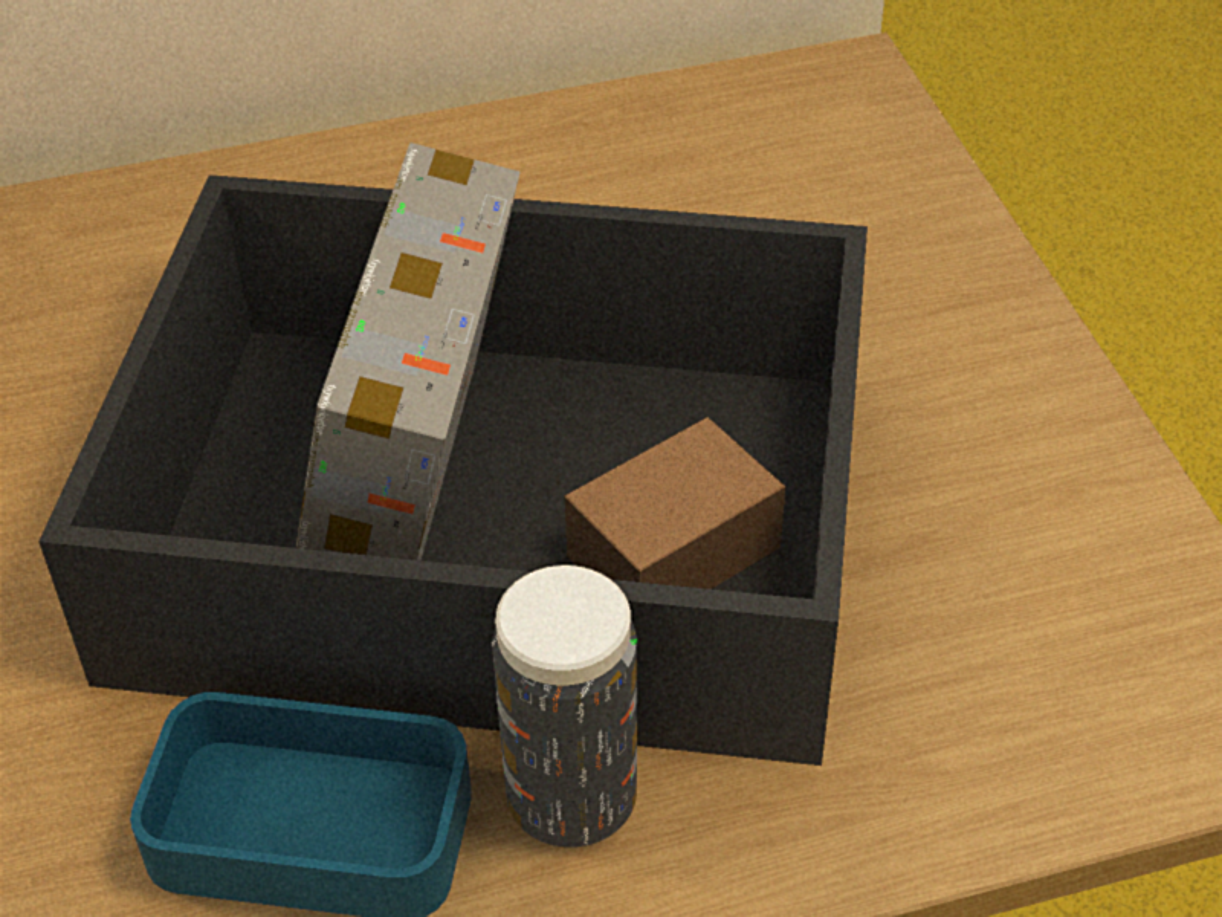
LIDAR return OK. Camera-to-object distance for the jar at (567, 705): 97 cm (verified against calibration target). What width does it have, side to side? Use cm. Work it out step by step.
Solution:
Depth ~ 97.0 cm (your figure)
Edge pixels: (498, 706), (636, 706)
Size in the image = 636 - 498 = 138 px
Focal length ~ 1890 px
Real size = depth * size in the image / focal length = 97.0 * 138 / 1890 = 7.1 cm
